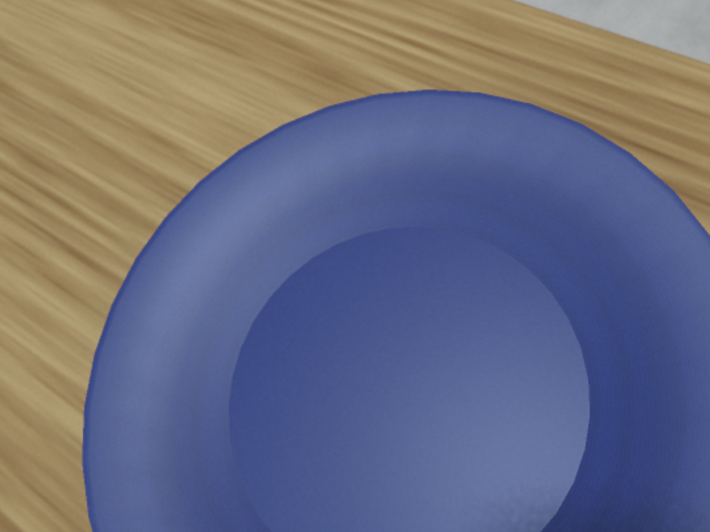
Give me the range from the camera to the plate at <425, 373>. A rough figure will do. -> 9 inches.
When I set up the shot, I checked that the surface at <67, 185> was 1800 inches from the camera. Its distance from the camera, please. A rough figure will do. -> That 1800 inches doesn't fit this picture. I'd estimate 12 inches.
